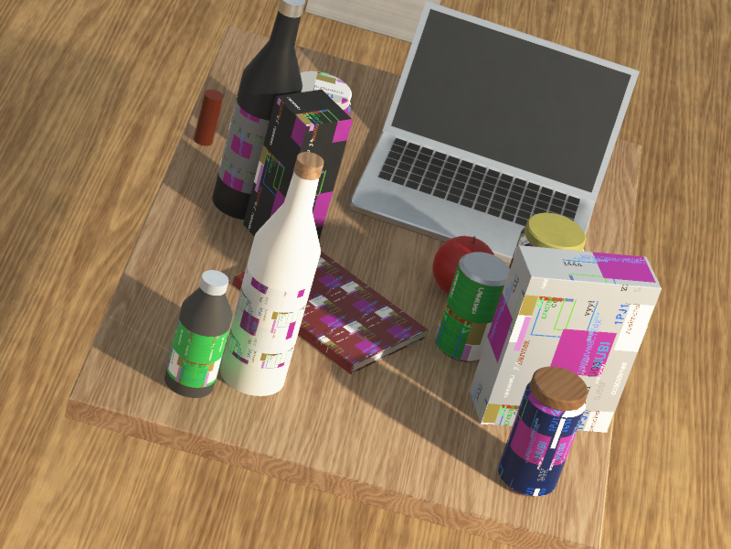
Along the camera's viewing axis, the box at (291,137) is 2.92 metres out.
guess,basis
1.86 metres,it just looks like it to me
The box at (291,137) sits 2.92 metres from the camera.
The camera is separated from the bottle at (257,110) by 2.96 metres.
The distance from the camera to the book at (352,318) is 2.9 metres.
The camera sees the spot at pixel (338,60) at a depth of 3.44 metres.
